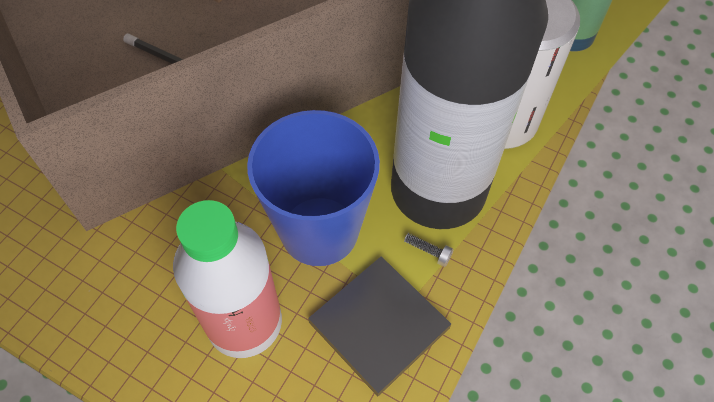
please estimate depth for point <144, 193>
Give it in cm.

about 50 centimeters

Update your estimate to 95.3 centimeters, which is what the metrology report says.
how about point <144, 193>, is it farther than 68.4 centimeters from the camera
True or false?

true

